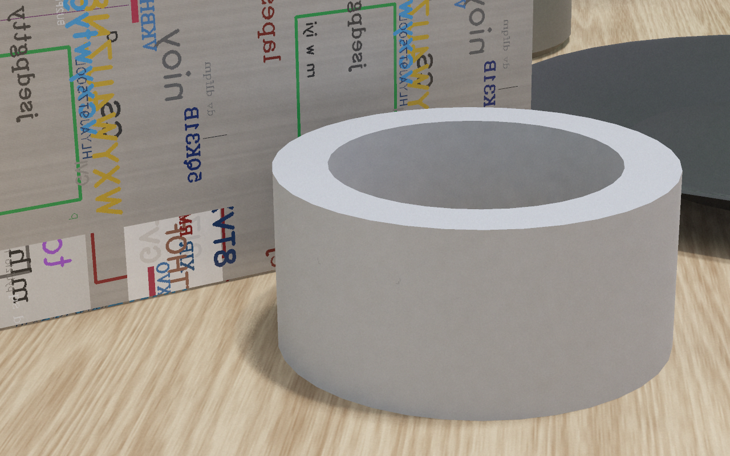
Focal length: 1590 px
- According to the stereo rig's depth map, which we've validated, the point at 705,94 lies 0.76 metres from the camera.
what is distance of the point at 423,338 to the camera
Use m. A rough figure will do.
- 0.45 metres
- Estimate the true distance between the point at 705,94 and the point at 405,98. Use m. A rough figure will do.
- 0.24 metres
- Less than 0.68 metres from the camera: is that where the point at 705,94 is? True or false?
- False
